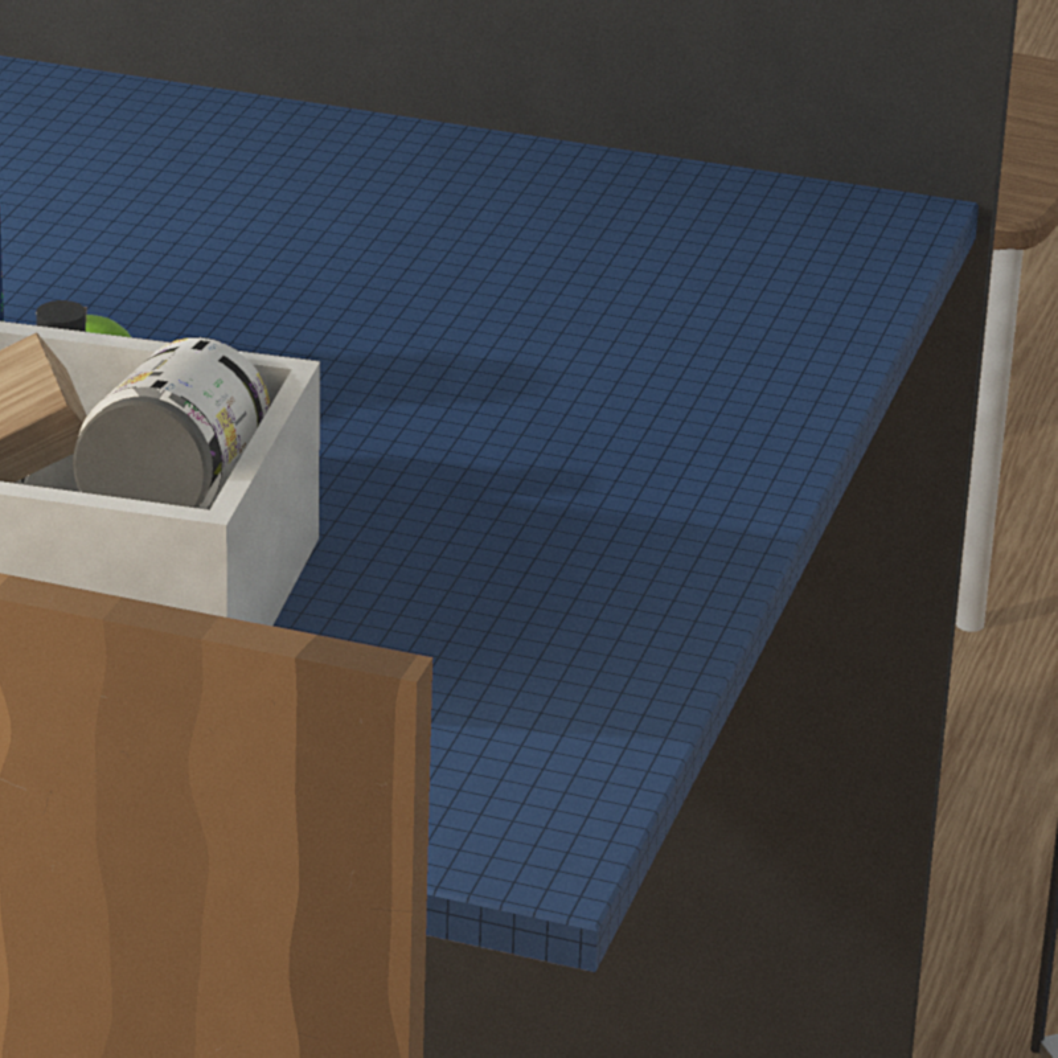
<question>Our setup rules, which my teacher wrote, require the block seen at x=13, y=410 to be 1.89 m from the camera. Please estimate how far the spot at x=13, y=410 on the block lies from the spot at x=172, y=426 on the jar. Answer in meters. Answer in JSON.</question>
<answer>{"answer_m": 0.1}</answer>
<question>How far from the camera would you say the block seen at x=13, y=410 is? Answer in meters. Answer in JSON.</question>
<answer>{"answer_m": 2.24}</answer>
